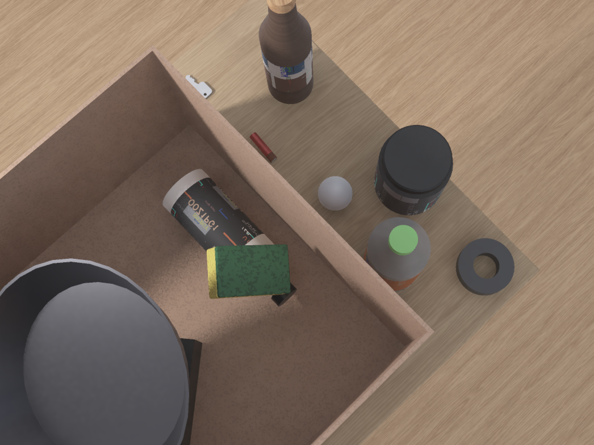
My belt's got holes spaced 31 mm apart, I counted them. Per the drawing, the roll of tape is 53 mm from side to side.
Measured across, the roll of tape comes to 53 mm.
